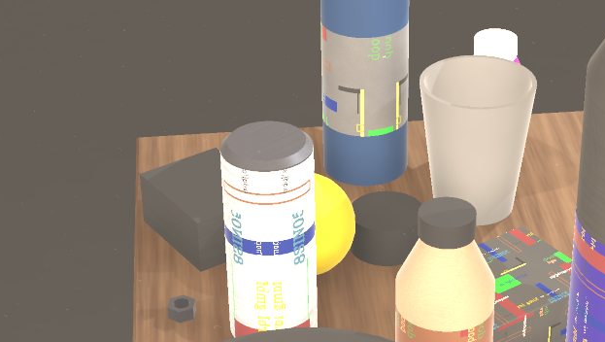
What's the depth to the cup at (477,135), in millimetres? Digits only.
1017
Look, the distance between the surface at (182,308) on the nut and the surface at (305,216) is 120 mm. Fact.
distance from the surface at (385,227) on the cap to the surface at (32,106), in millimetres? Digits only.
2072
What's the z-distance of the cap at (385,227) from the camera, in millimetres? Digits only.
1026
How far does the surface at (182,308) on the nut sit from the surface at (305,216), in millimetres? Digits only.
120
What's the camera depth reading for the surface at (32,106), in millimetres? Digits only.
3013
